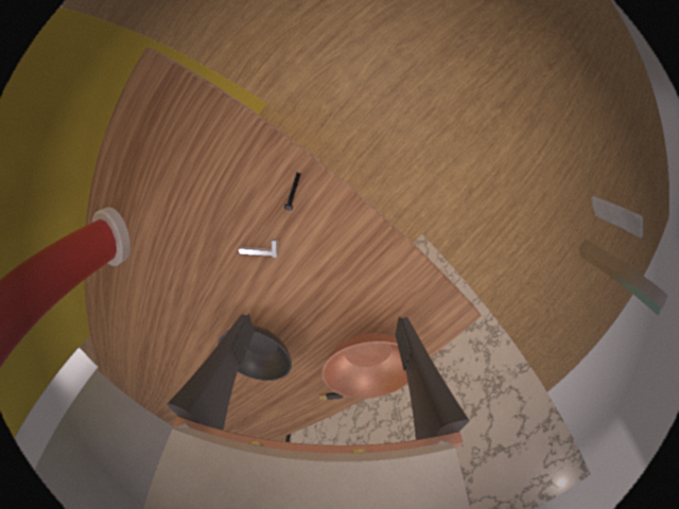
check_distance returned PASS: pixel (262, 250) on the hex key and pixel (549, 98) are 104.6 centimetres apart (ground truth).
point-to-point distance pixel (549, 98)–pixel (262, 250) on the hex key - 104.6 centimetres
